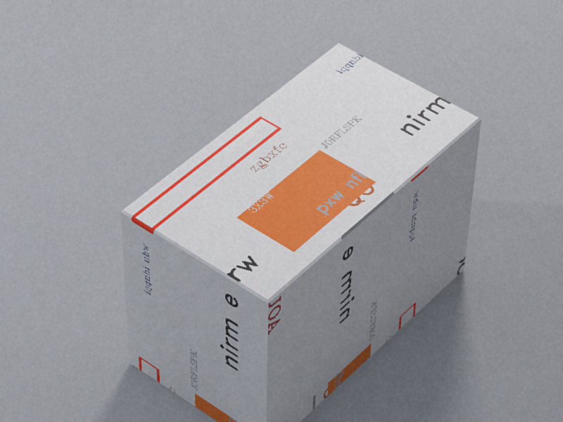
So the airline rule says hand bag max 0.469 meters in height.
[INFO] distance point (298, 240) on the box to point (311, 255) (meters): 0.008
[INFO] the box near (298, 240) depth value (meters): 0.68
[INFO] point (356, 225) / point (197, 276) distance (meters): 0.059
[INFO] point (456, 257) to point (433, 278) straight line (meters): 0.015
